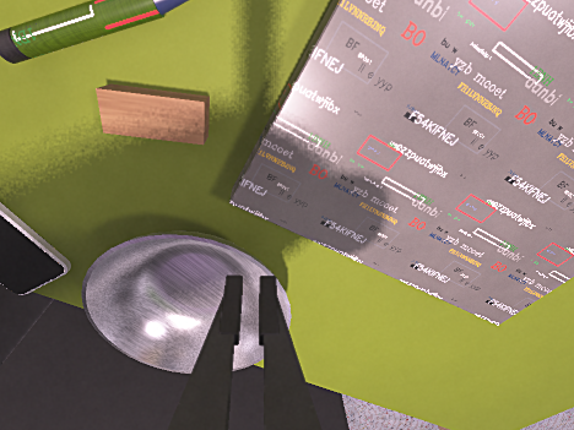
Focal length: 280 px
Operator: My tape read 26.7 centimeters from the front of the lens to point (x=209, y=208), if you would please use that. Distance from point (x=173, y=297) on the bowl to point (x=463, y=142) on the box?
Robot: 31.4 centimeters.
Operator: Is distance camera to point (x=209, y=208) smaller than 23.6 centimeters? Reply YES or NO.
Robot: NO.
